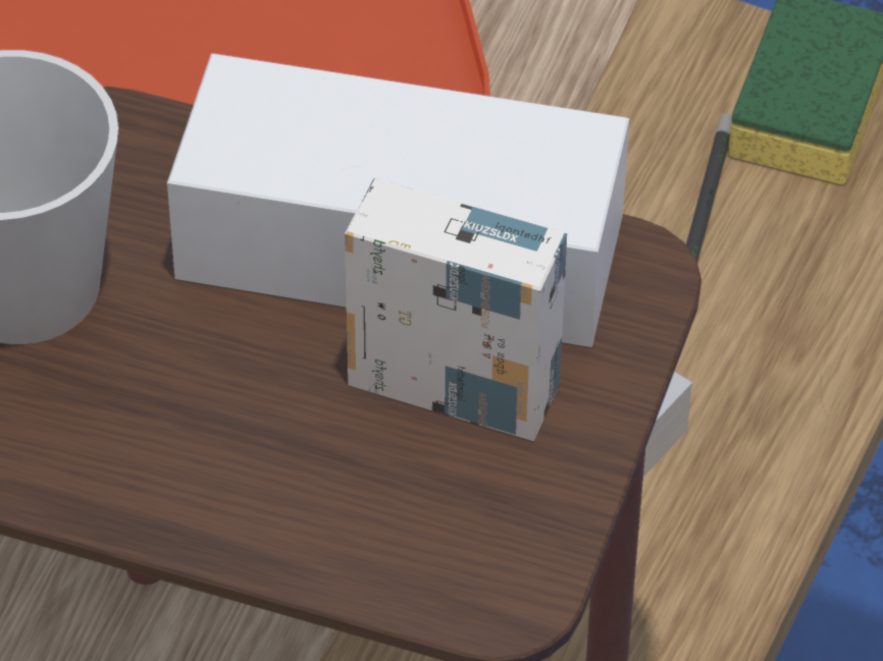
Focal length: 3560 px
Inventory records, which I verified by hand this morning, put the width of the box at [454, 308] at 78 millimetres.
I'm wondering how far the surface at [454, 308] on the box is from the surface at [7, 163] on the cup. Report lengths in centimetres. 18.3 cm
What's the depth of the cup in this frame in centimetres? 126.7 cm
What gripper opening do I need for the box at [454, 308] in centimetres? 7.8 cm
